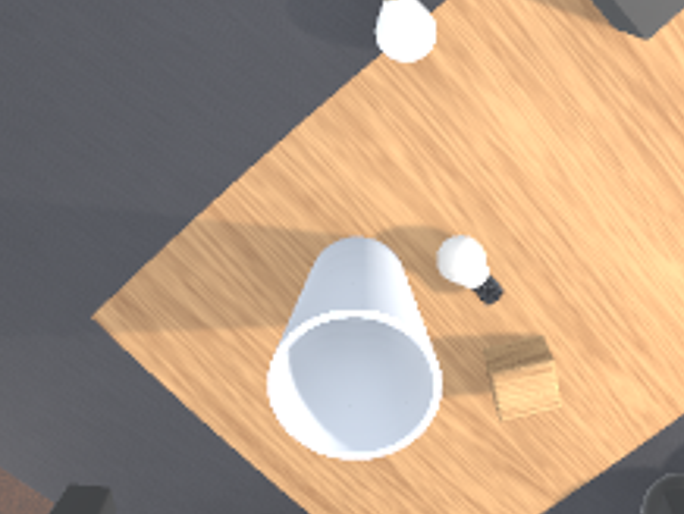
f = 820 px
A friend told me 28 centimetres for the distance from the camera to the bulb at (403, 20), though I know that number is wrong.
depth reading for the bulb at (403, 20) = 33.1 centimetres
